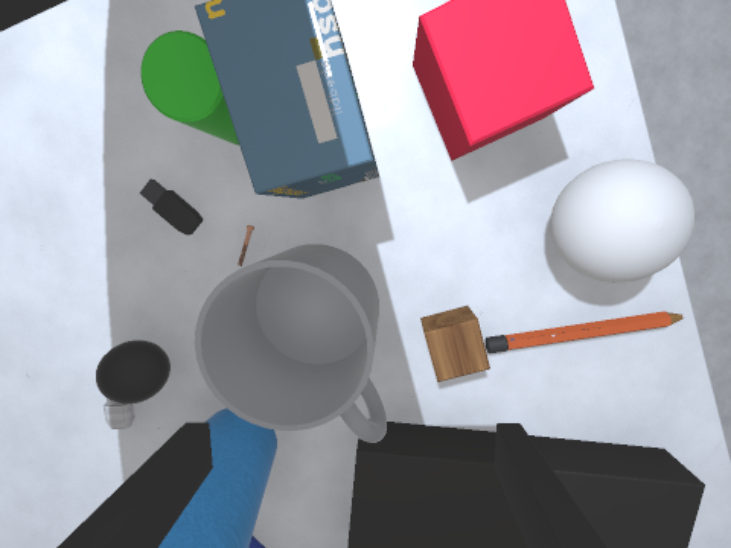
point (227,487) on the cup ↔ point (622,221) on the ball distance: 236 mm.
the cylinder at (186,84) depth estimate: 167 mm.
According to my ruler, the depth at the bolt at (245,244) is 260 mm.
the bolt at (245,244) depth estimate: 260 mm.
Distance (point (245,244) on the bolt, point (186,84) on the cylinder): 107 mm.
